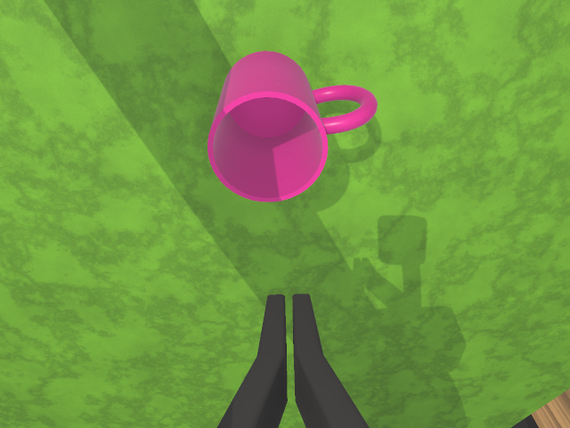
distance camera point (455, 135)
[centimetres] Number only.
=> 31
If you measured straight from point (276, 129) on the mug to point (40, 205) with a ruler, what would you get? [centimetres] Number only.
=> 21.8
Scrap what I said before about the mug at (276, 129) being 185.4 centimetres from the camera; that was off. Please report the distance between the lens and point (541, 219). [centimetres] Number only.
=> 36.5
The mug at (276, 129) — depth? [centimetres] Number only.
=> 29.6
